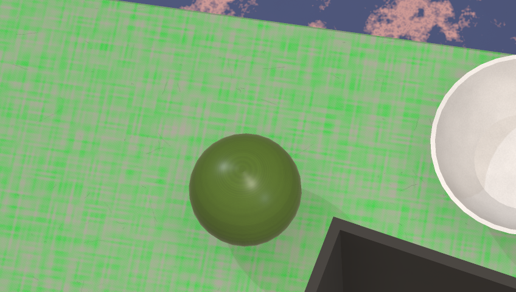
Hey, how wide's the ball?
0.07 m

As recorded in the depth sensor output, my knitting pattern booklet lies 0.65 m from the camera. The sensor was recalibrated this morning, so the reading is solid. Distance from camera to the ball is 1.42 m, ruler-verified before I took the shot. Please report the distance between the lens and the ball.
1.42 m

